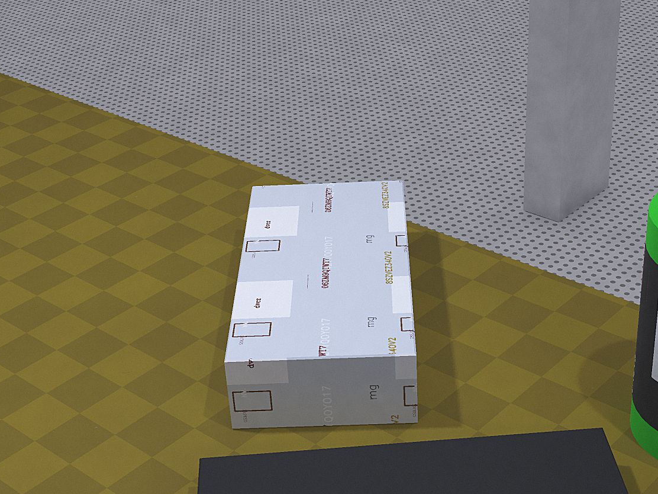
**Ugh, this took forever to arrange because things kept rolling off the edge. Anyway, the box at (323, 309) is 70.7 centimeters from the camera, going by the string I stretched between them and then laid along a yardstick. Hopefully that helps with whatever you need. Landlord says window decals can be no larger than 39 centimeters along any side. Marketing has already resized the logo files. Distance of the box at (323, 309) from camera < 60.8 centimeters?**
Nope

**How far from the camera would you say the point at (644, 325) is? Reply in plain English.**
62.9 centimeters from the camera.

